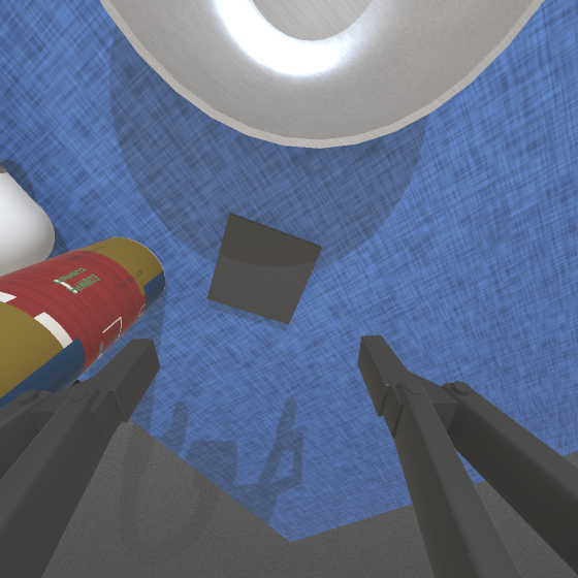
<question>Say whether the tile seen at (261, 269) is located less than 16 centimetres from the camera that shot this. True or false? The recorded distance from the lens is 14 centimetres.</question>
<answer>true</answer>
